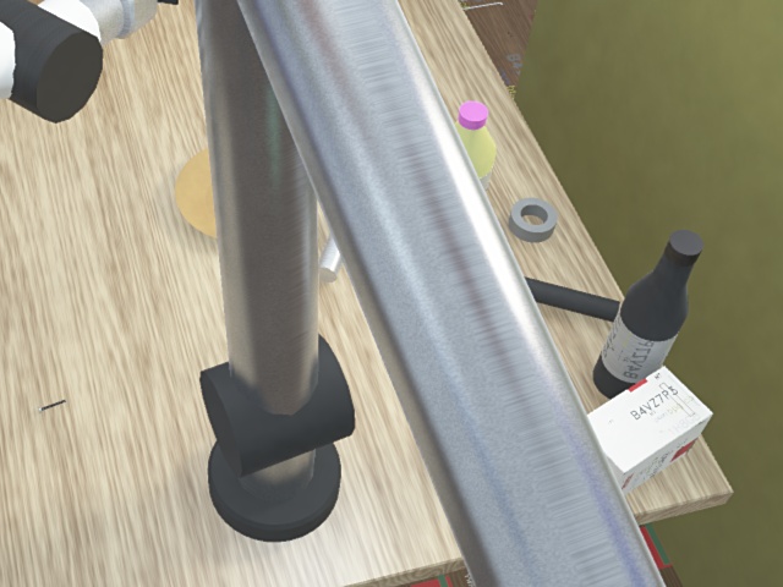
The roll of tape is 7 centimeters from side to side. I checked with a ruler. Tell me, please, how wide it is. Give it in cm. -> 7 cm
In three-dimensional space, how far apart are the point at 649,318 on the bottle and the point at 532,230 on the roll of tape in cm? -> 33.6 cm
